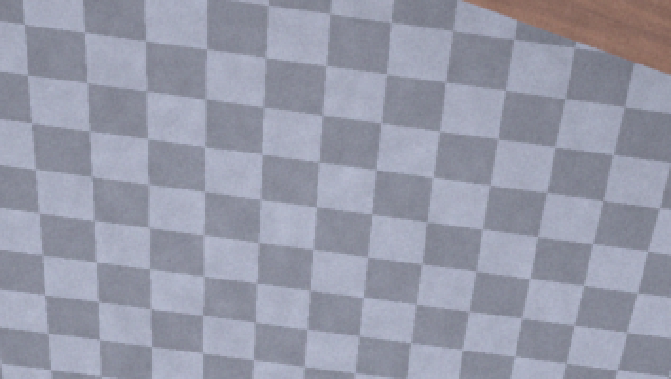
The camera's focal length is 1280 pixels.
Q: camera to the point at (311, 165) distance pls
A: Approx. 28.5 cm.
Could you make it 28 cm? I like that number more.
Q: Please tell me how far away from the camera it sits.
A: Approx. 28.5 cm.
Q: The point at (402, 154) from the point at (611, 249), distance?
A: Approx. 5.3 cm.
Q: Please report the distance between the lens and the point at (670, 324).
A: Approx. 29.8 cm.
